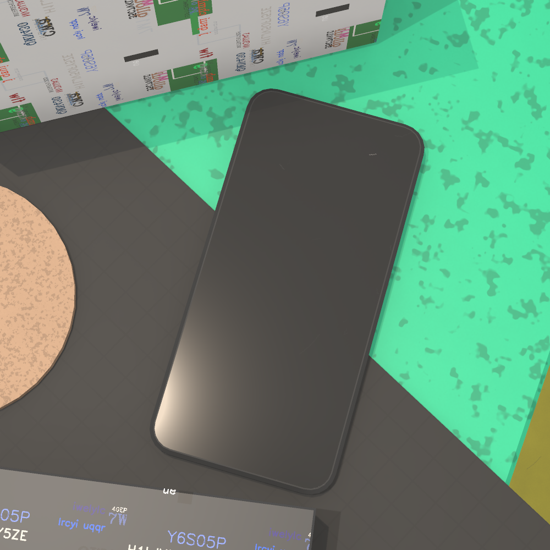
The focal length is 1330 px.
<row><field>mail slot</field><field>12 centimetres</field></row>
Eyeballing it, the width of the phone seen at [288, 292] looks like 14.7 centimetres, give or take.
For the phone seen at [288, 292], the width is 7.2 centimetres.
